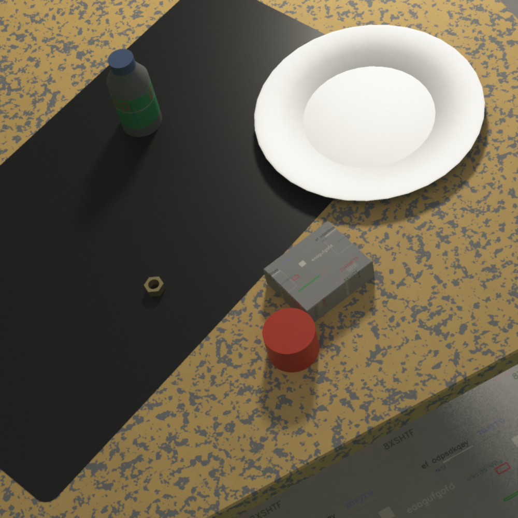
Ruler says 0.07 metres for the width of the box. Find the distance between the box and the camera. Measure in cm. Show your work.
Real size = 7.0 cm (as stated)
Opposite edges: (283, 299), (354, 245)
Size in the image = √((354 - 283)² + (299 - 245)²) = 89 px
Focal length ≈ 1250 px
Depth = focal length · real size / size in the image = 1250 · 7.0 / 89 = 98.3 cm
